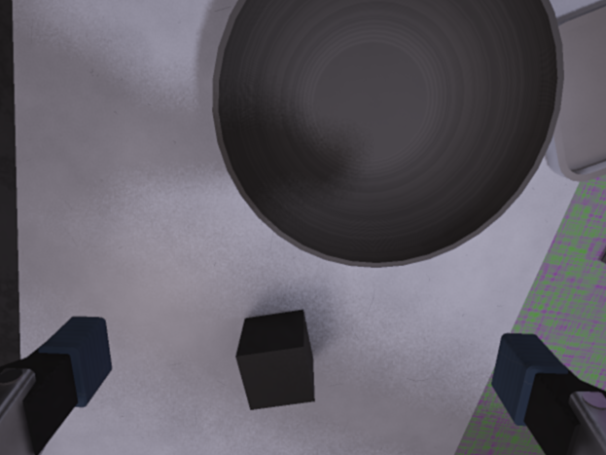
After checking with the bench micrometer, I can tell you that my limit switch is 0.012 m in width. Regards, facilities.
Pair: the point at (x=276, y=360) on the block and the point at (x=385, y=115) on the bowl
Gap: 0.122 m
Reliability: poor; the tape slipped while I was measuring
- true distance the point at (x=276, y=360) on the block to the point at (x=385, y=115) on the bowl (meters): 0.166
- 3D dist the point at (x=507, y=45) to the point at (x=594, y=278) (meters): 0.182
